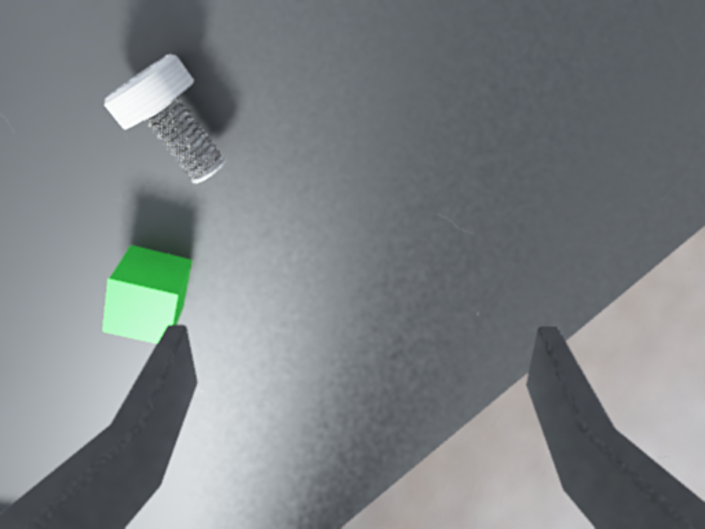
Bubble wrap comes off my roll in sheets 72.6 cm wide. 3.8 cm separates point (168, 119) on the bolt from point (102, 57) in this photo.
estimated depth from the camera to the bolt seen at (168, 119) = 20.1 cm
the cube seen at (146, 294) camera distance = 23.2 cm
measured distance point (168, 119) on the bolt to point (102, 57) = 3.8 cm
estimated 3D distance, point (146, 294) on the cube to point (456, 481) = 42.7 cm
